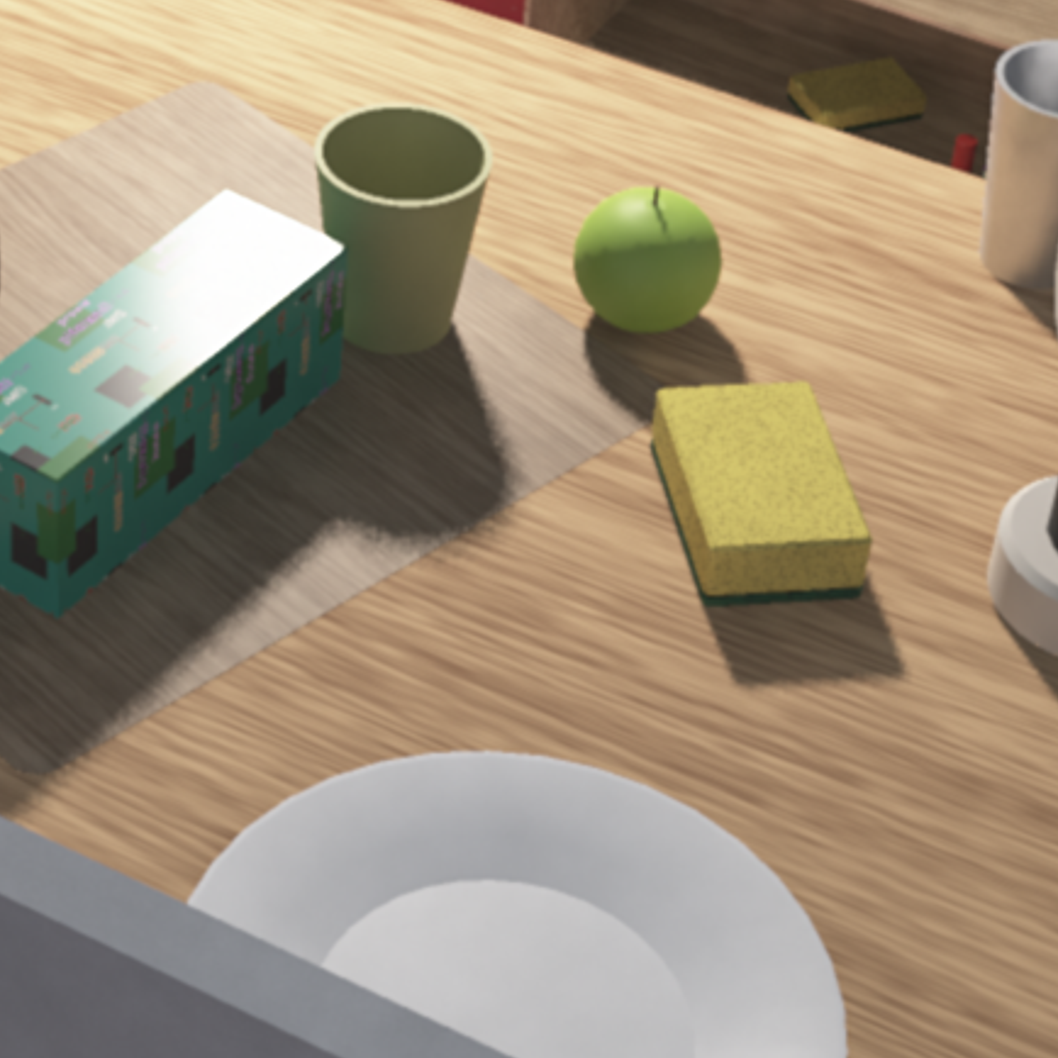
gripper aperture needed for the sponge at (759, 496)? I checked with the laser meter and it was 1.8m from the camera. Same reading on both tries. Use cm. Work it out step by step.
Distance = 180.0 cm (your figure)
Opposite edges: (677, 521), (841, 467)
Span in pixels = √((841 - 677)² + (521 - 467)²) = 173 px
Focal length ≈ 3150 px
True span = distance × span in pixels / focal length = 180.0 × 173 / 3150 = 9.9 cm
